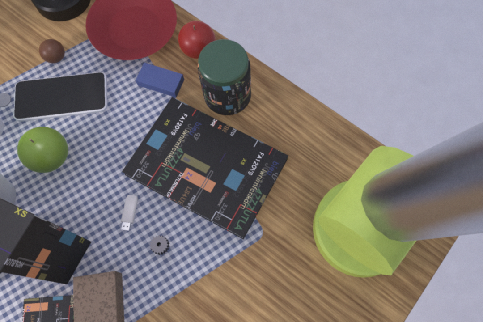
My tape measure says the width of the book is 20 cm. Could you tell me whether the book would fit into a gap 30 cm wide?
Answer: yes
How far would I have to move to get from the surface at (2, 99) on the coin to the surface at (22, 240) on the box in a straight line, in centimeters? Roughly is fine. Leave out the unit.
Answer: 48
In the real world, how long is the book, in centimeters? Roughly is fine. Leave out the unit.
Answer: 29
